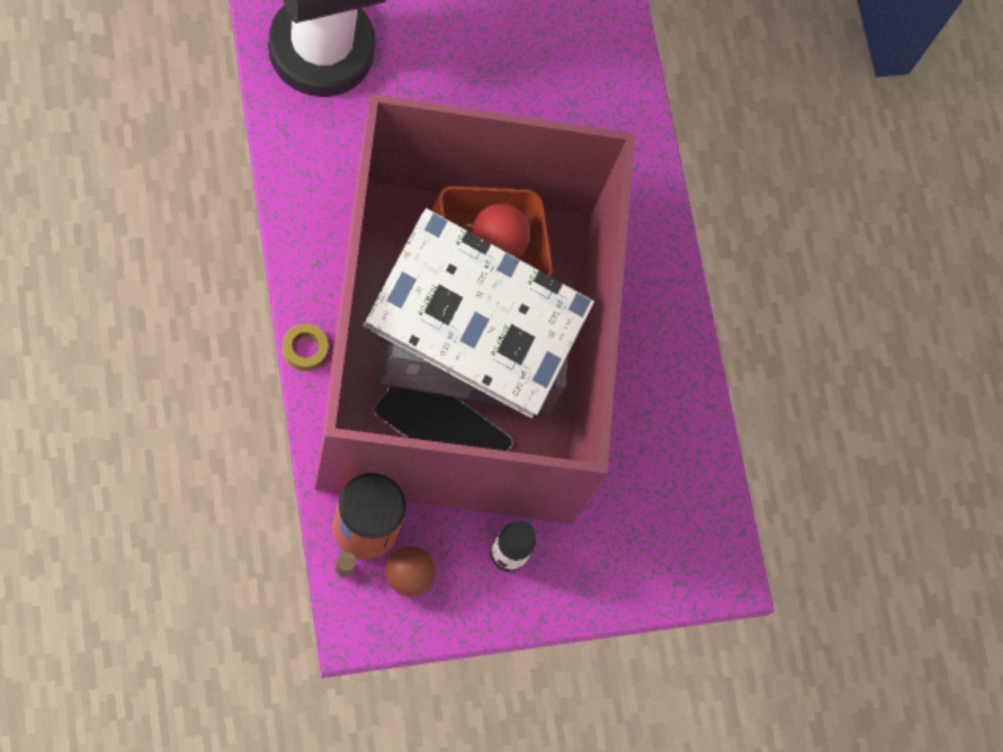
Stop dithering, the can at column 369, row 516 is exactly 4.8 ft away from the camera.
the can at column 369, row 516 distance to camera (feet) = 4.8
